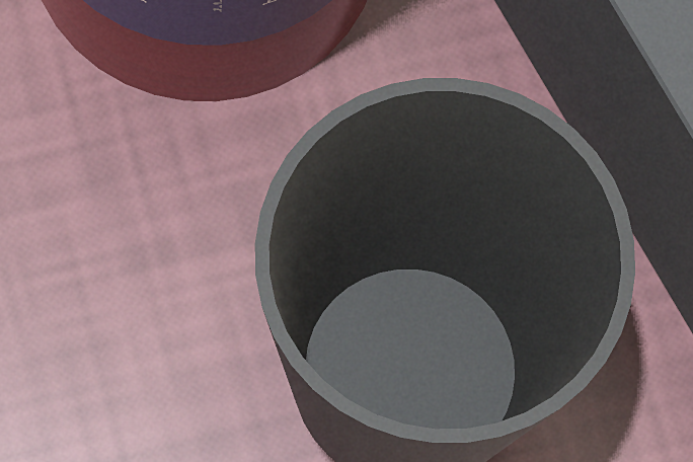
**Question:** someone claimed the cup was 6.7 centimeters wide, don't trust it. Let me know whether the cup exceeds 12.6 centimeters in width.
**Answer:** no

